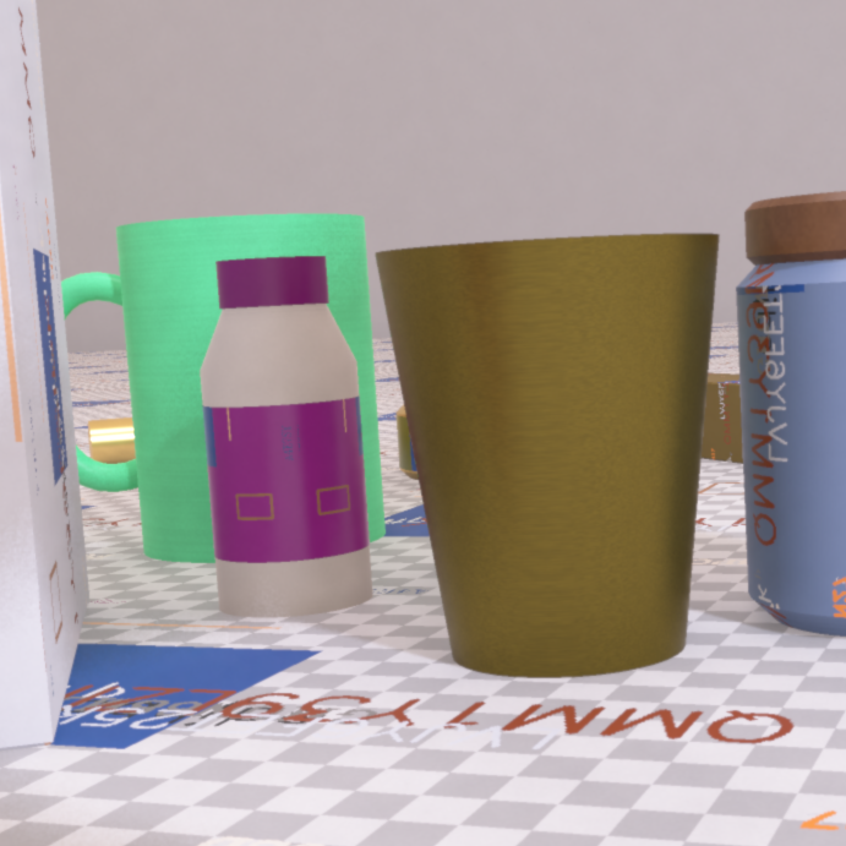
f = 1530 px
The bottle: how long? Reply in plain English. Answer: The longest visible dimension of the bottle is 9.6 cm.
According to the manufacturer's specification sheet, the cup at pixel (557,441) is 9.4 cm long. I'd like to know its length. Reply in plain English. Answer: The span of the cup at pixel (557,441) along its longest direction is 9.4 cm.
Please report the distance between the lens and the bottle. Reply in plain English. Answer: Measured from the camera, the bottle is 40.8 cm away.
